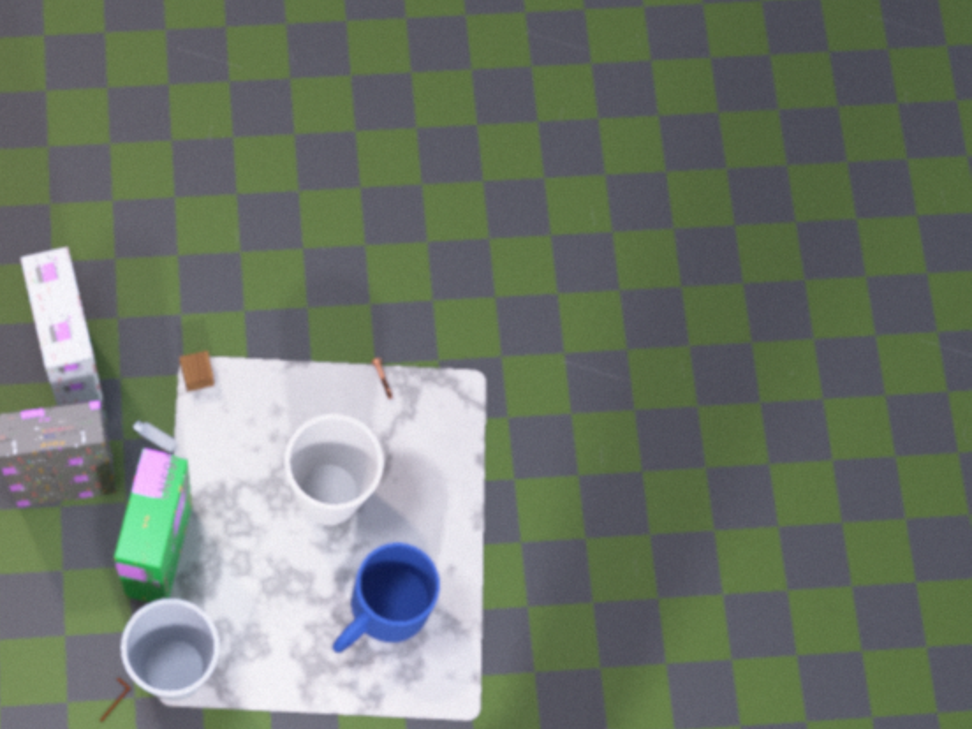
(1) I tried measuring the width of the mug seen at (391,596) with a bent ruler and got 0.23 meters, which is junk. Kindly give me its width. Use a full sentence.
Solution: The width across the mug seen at (391,596) works out to 0.07 meters.
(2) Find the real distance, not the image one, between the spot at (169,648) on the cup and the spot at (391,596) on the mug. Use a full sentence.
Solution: As the crow flies, the spot at (169,648) on the cup to the spot at (391,596) on the mug is 0.19 meters.
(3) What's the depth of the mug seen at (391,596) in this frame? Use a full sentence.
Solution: The distance between the lens and the mug seen at (391,596) is 1.68 meters.
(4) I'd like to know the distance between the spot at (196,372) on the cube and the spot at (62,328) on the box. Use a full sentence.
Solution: Measured in 3D, the distance from the spot at (196,372) on the cube to the spot at (62,328) on the box is 0.19 meters.
